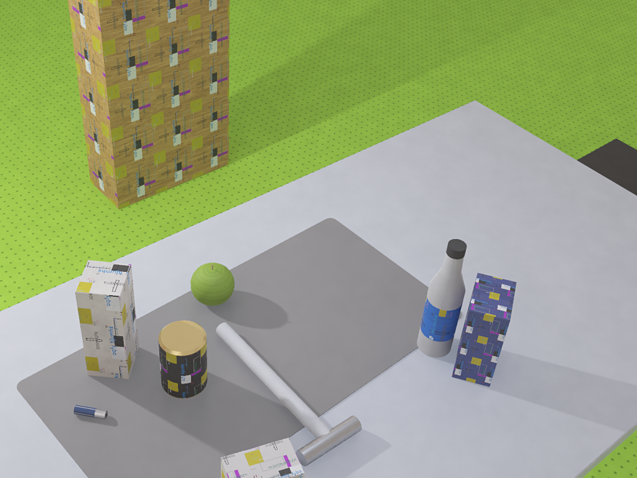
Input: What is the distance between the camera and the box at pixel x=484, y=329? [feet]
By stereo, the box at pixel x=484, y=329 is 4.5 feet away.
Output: 4.5 feet
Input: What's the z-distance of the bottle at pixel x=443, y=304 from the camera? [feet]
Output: roughly 4.6 feet
